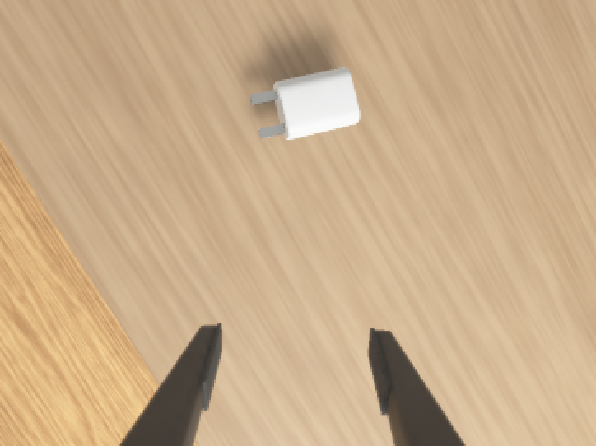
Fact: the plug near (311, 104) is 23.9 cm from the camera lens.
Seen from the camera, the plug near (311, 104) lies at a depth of 23.9 cm.
